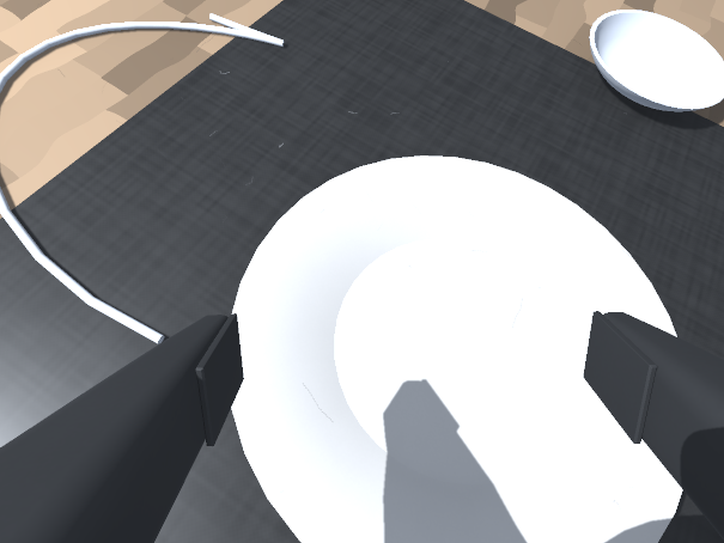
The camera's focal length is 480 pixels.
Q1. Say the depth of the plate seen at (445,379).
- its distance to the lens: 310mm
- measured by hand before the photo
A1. 310mm

